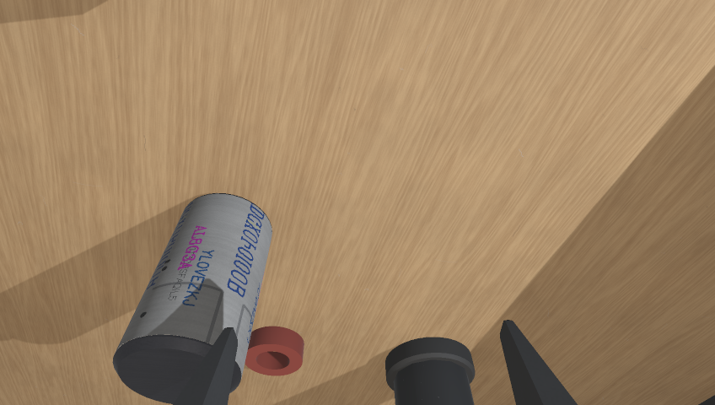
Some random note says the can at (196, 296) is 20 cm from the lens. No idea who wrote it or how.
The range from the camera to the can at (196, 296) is 22 cm.
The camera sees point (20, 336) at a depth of 40 cm.
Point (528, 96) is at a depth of 25 cm.
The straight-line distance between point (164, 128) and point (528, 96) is 23 cm.
